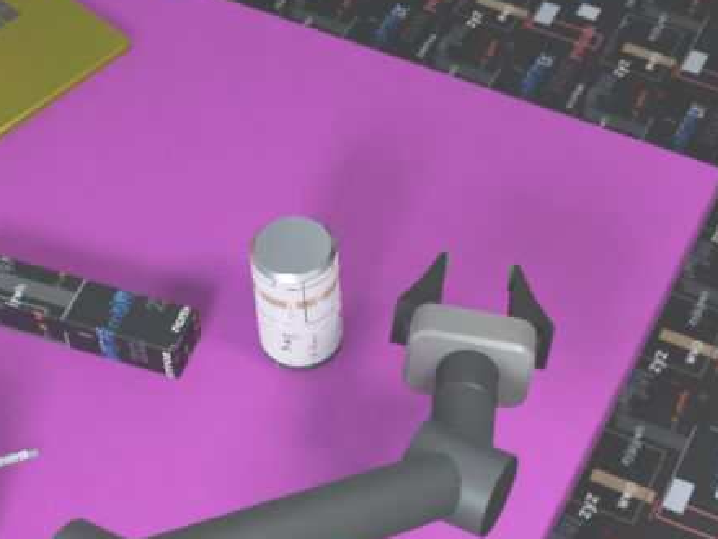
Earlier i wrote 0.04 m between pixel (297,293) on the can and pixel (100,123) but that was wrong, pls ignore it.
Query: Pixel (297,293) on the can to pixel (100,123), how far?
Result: 0.35 m
